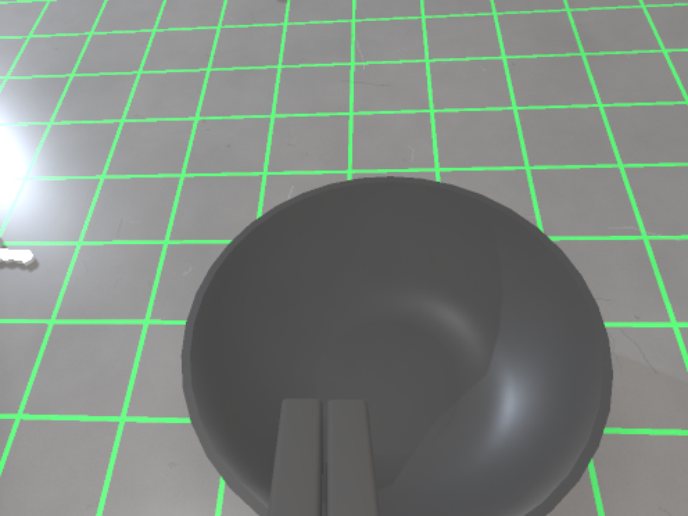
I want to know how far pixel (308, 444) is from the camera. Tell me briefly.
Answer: Maybe 12.5 centimetres.
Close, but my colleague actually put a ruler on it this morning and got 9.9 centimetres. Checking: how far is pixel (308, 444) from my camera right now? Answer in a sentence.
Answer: It's 9.9 centimetres, as stated.
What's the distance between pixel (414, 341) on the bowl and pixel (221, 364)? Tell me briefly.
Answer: Straight line: 6.2 centimetres.
